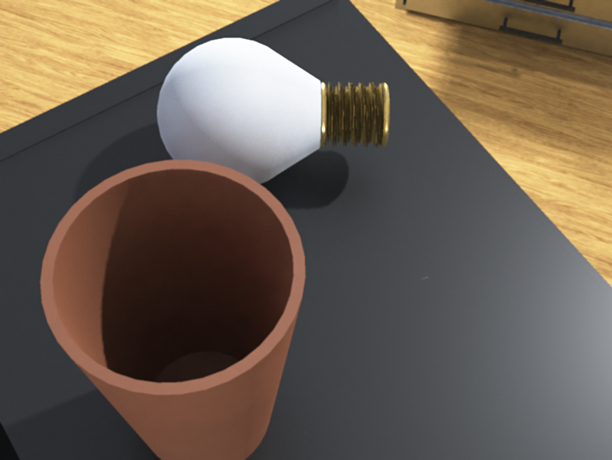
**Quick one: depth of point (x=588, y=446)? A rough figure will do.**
About 32 cm.

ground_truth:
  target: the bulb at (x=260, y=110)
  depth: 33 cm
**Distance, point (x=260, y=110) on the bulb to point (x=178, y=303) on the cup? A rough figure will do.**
About 8 cm.

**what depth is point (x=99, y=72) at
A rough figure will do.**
About 200 cm.

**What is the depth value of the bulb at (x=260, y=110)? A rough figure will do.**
33 cm.

